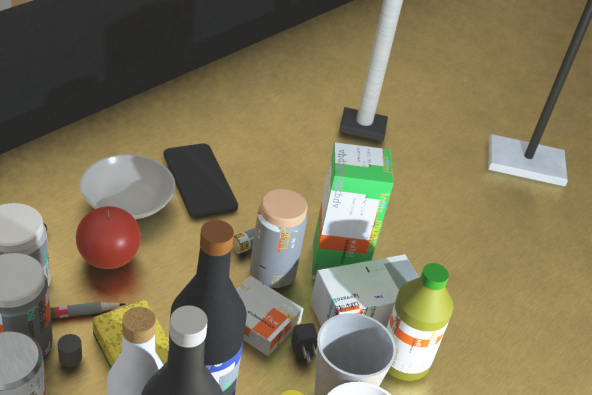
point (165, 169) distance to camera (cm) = 122.7
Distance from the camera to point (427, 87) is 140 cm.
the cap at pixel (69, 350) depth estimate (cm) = 88.8
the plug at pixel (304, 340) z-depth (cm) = 93.4
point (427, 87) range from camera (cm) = 140
